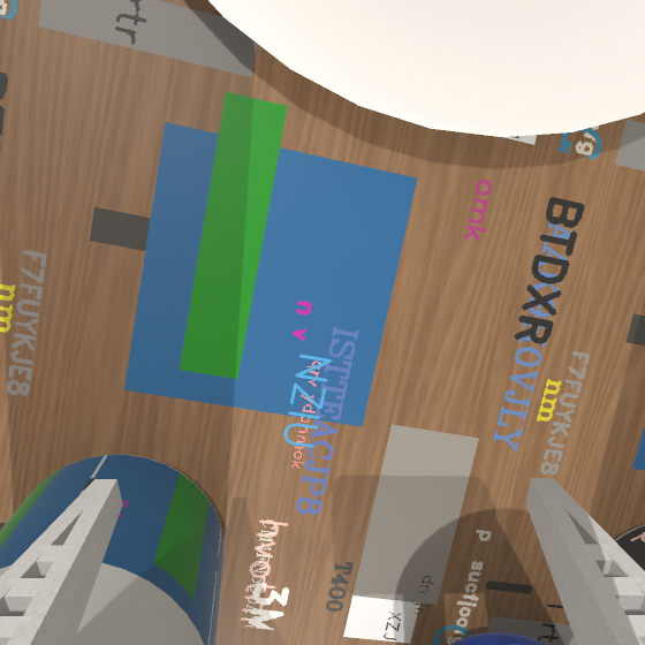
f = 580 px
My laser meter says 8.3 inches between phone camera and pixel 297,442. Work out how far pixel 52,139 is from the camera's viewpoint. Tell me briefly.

It's 7.2 inches away.

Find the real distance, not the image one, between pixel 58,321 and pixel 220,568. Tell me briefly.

It comes to 3.9 inches.

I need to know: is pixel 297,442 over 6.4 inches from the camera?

yes

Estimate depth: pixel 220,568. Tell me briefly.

The depth is 7.6 inches.

